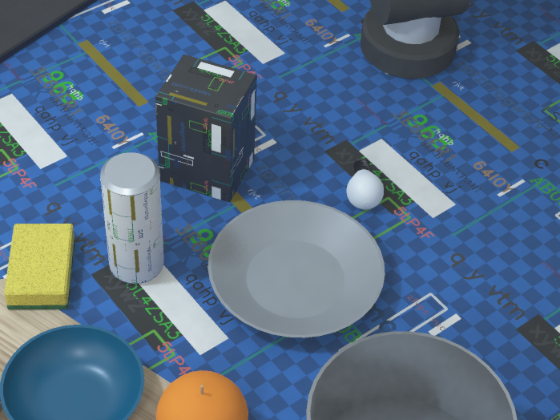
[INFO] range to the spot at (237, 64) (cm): 138.3
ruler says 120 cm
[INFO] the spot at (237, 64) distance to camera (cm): 120
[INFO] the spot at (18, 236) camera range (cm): 100.9
